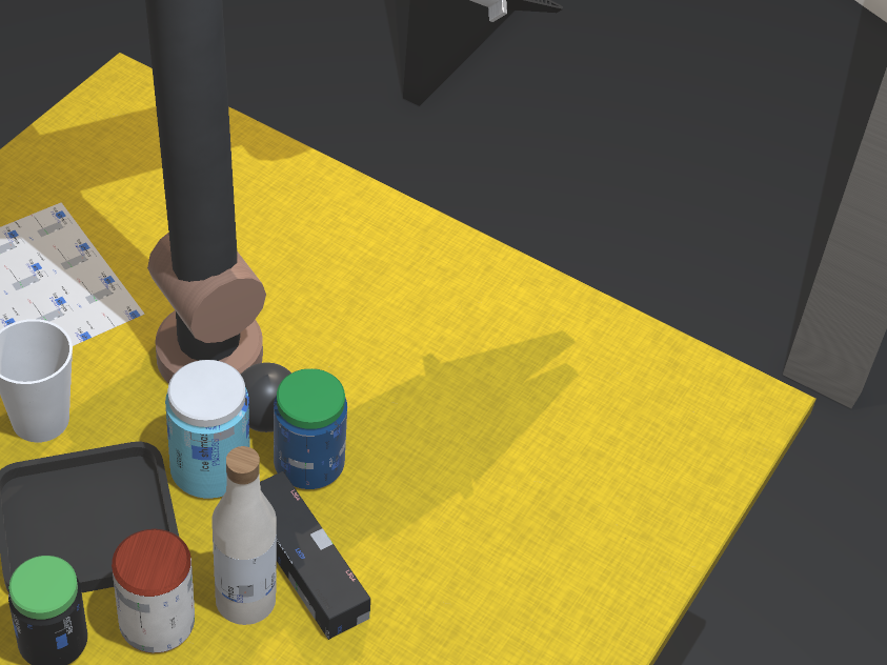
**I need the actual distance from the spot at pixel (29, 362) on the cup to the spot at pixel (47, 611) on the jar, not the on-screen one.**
0.34 metres.

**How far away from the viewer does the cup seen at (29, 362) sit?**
1.83 metres.

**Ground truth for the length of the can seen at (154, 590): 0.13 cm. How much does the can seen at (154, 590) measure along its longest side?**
About 0.13 metres, going by the photo. Is 0.13 cm a typo?

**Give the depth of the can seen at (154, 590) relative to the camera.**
1.59 metres.

